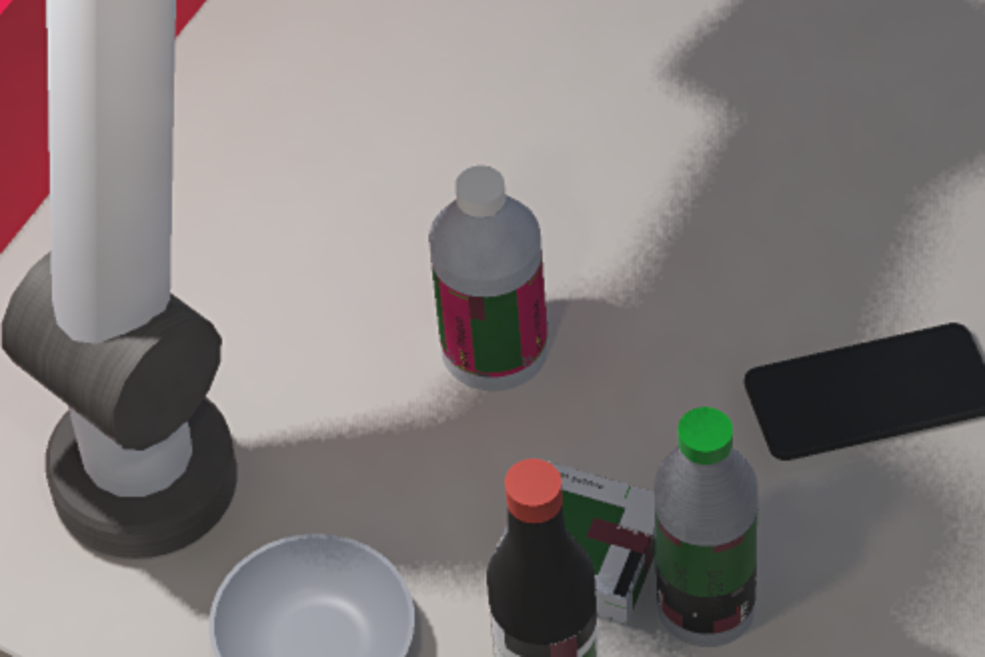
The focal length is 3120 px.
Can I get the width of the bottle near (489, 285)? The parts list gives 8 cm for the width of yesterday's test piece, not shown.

About 7 cm.

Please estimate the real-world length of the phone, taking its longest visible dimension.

Estimated 14 cm.

